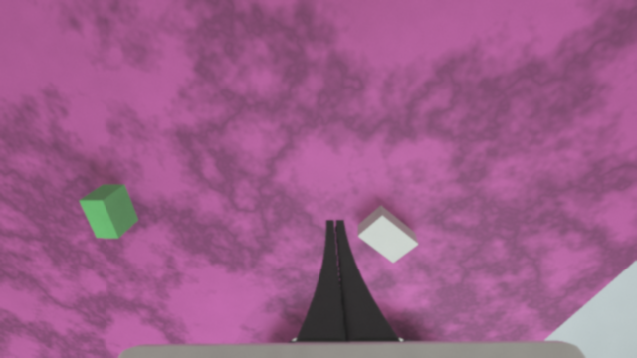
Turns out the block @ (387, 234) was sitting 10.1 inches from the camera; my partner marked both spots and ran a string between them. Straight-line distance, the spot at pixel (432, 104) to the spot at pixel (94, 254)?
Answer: Approx. 14.1 inches
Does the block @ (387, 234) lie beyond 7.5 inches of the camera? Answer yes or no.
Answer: Yes
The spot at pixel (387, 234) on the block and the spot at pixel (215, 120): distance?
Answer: Approx. 6.5 inches
